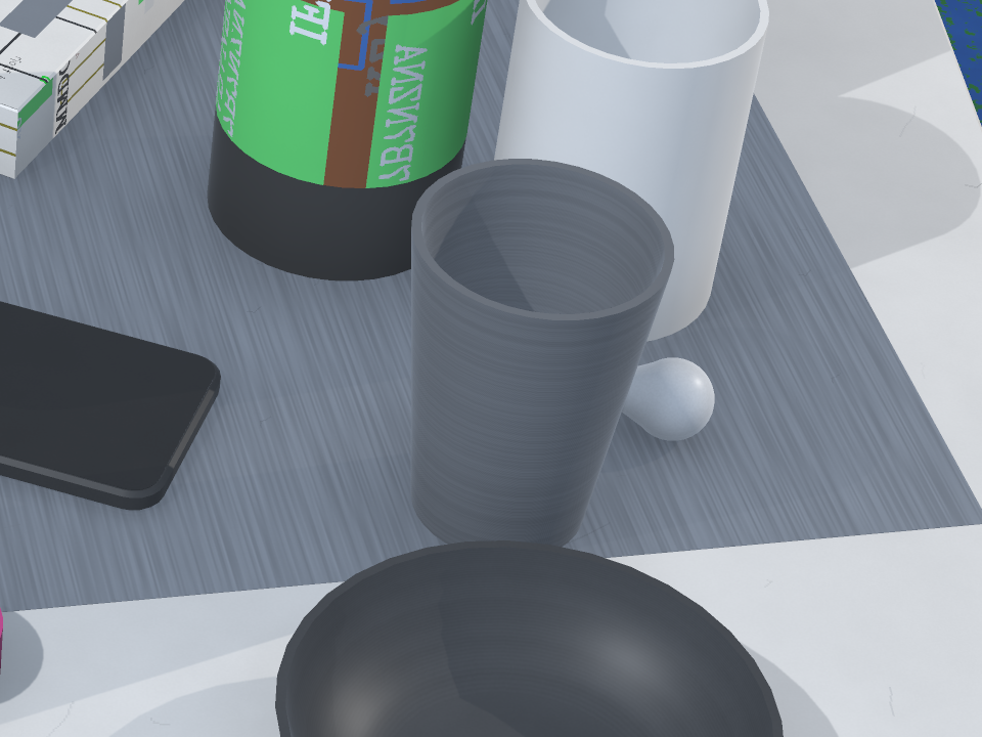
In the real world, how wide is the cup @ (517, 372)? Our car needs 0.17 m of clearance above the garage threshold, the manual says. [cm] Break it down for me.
Depth: about 106.0 cm
Edge pixels: (411, 352), (641, 352)
Apparent span = 641 - 411 = 230 px
Focal length: about 3470 px
Physical span = depth * apparent span / focal length = 106.0 * 230 / 3470 = 7.0 cm
